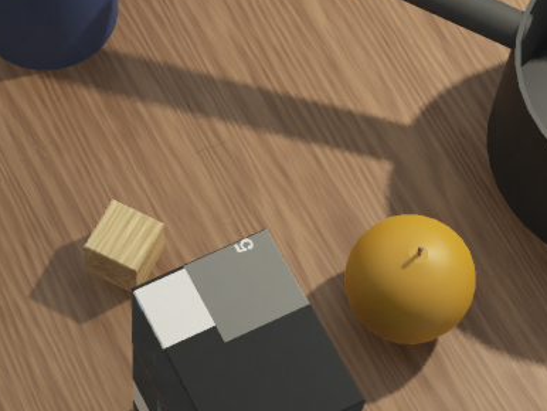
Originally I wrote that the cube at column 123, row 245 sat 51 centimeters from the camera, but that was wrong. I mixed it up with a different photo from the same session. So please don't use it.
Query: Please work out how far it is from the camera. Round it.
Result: ~92 centimeters
